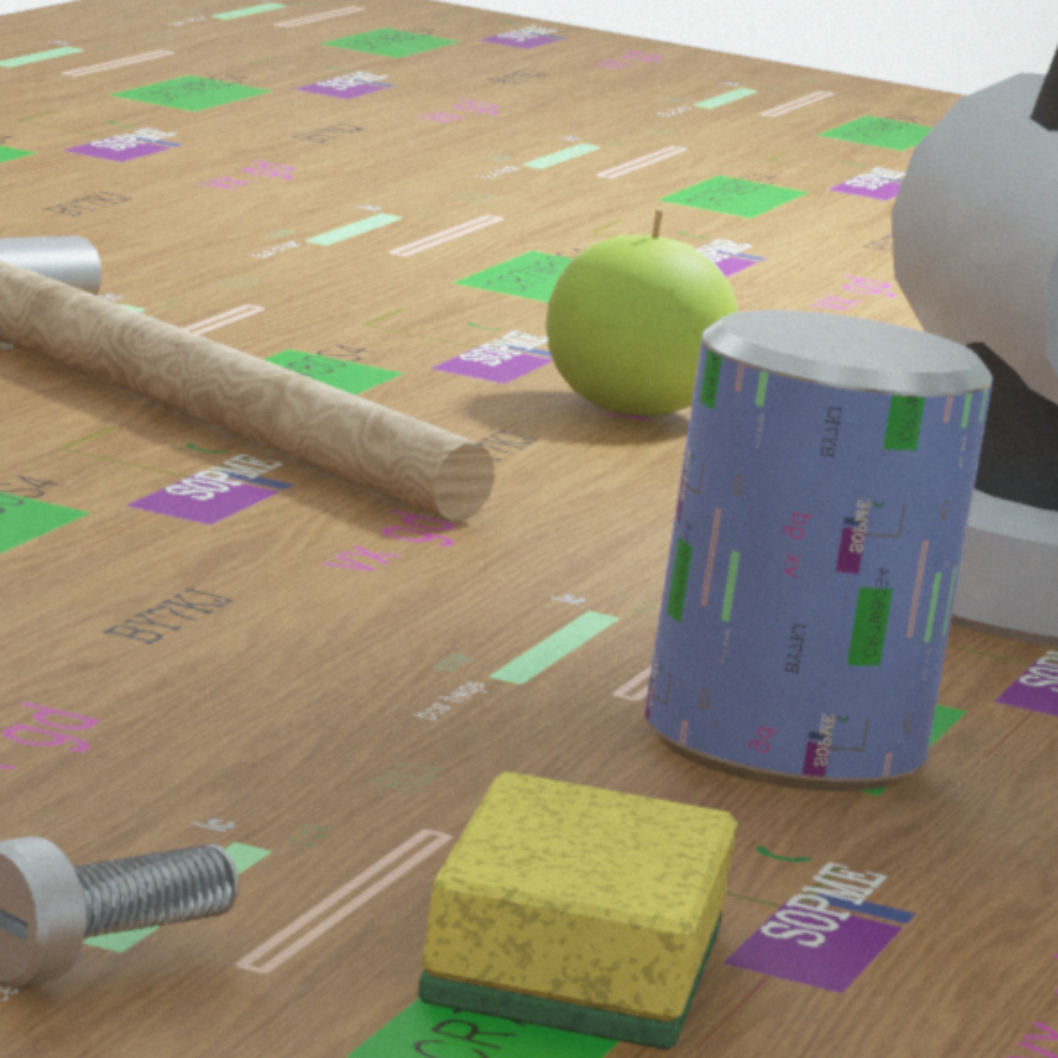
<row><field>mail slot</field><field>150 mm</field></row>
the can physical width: 72 mm.
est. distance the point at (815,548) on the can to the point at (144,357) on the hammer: 383 mm.
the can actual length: 123 mm.
